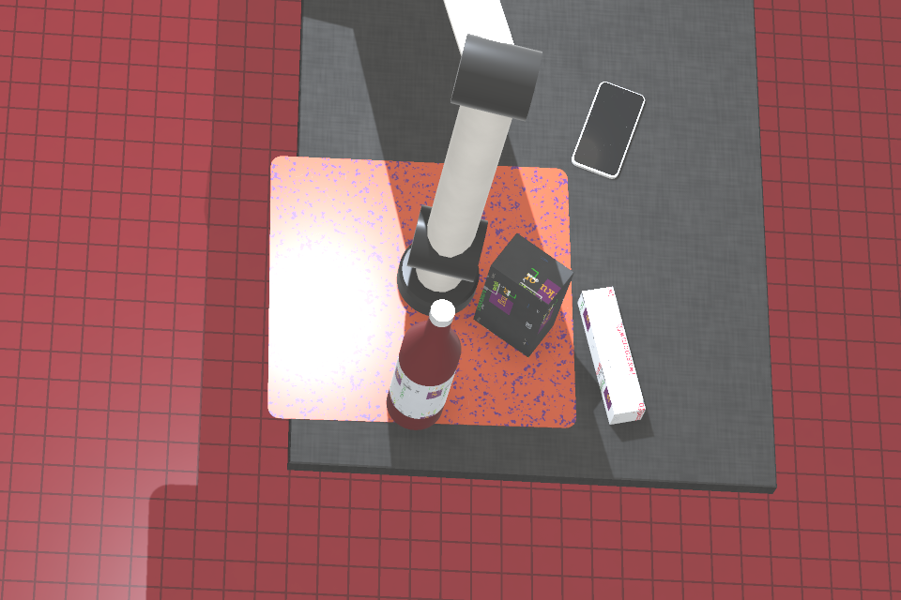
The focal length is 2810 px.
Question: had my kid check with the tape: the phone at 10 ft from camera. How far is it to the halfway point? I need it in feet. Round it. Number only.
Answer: 5

